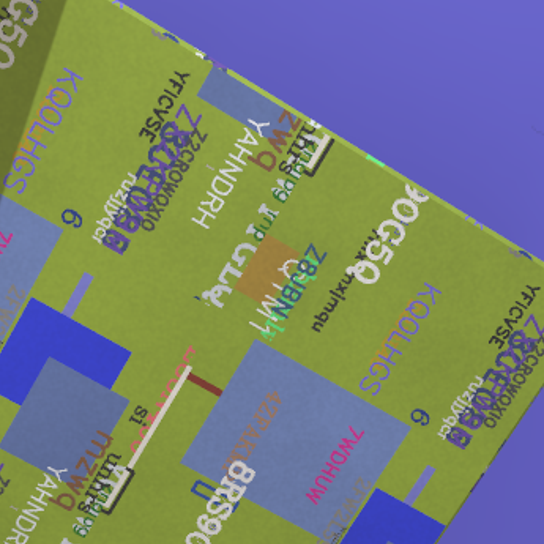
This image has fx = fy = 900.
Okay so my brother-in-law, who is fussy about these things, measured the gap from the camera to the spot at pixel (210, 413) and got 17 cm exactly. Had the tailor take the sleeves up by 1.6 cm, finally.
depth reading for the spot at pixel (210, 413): 17 cm
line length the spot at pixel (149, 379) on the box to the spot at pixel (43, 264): 3 cm
